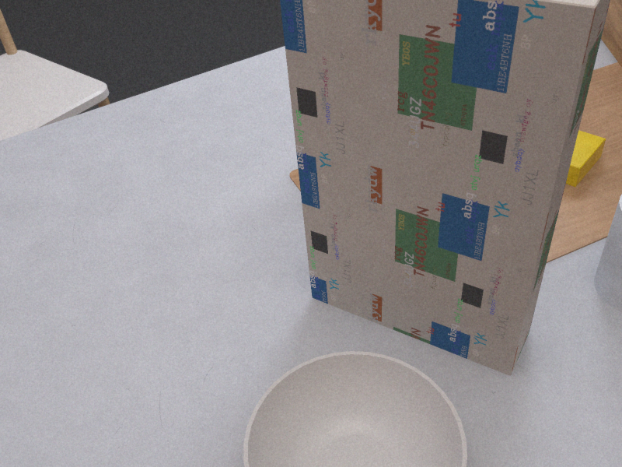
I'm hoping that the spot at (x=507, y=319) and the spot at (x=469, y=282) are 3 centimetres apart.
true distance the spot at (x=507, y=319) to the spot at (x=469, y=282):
4 centimetres
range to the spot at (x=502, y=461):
47 centimetres
